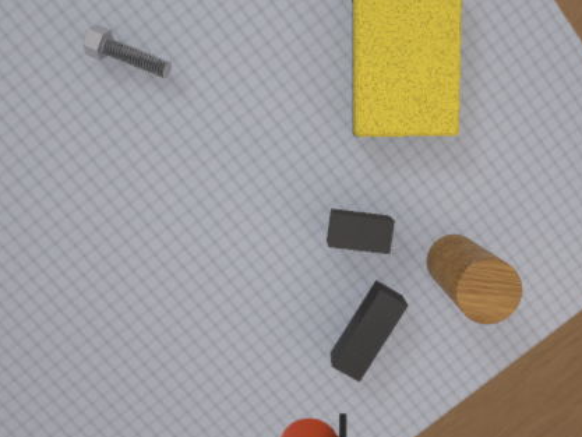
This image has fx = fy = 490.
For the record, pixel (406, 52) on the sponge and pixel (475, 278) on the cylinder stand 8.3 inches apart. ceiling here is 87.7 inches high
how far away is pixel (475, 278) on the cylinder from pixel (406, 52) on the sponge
8.3 inches

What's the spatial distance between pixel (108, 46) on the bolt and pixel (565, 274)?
20 inches

